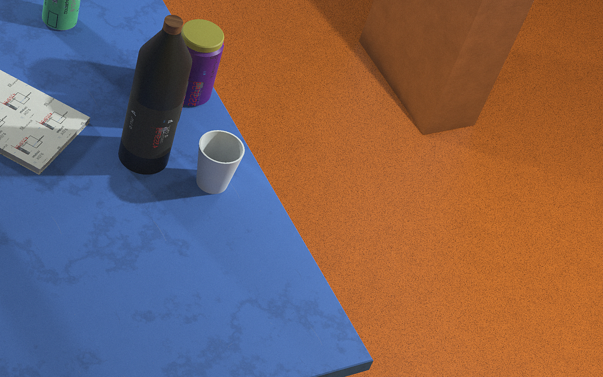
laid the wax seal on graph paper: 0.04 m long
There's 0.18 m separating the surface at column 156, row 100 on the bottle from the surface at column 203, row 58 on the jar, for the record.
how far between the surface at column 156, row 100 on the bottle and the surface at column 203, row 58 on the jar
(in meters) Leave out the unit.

0.18

